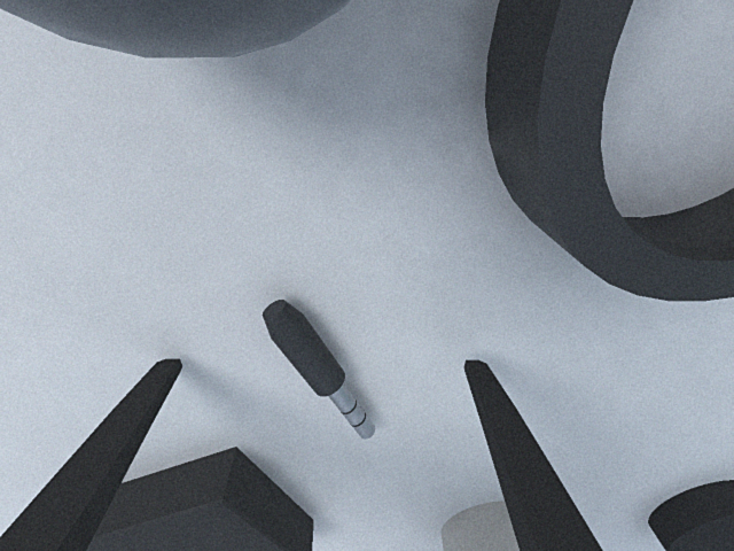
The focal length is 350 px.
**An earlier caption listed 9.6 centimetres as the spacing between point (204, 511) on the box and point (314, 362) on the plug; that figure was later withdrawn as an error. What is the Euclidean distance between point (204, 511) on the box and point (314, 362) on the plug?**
7.1 centimetres

